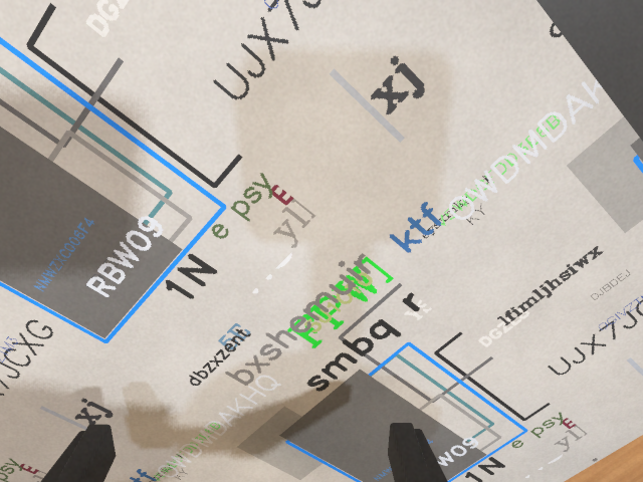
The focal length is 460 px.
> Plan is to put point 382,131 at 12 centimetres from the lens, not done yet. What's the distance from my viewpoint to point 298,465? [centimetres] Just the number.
14.6
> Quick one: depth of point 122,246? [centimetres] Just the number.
10.3
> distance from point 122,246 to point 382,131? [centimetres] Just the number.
6.4
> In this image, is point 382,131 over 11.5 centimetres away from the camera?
no
